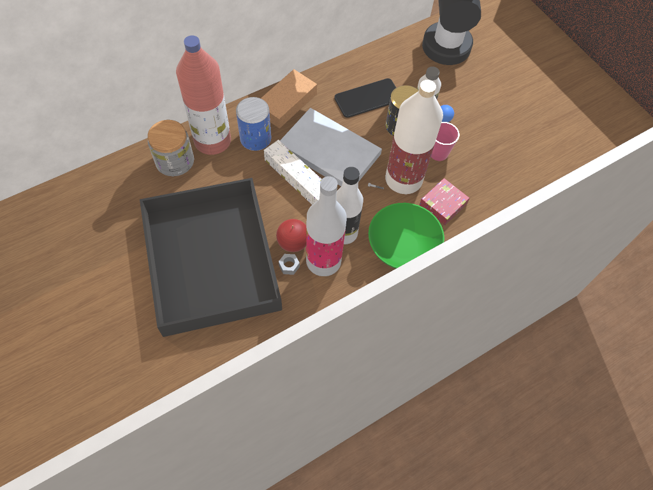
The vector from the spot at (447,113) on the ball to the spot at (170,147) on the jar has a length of 0.7 metres.
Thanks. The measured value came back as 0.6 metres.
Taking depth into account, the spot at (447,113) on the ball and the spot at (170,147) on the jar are 0.6 metres apart.
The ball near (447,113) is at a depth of 1.4 metres.
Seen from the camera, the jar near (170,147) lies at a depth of 1.2 metres.
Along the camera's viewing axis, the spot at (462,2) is 1.3 metres out.
